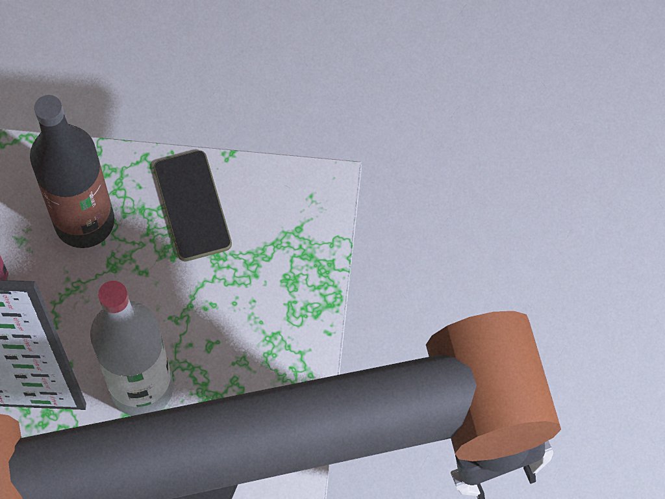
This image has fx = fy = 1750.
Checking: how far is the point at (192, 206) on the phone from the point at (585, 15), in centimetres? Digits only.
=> 111
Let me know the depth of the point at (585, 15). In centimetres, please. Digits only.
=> 305
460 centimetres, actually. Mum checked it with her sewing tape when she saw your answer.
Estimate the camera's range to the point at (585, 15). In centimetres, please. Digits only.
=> 460
